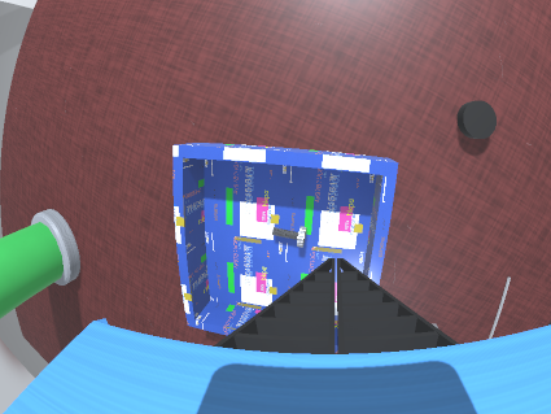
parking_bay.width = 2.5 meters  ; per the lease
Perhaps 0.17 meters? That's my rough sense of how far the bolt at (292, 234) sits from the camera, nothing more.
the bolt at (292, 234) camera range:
0.197 meters
